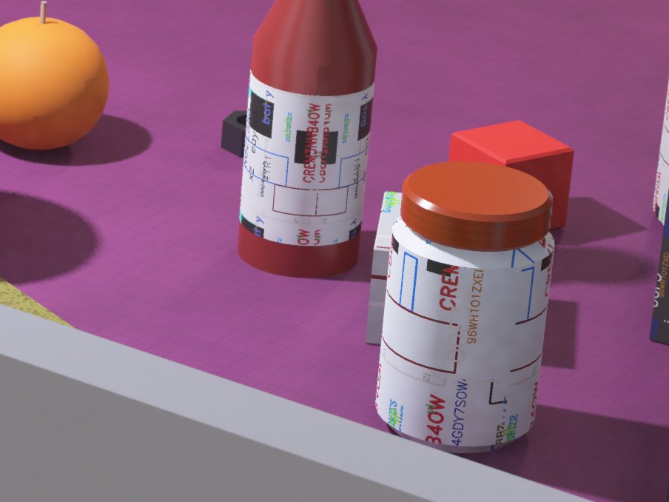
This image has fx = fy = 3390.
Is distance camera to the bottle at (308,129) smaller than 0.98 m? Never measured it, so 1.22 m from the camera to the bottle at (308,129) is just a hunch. No
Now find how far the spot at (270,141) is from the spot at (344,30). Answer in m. ~0.06 m
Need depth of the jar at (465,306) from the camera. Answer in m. ~1.27 m
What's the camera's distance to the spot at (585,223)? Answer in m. ~1.53 m
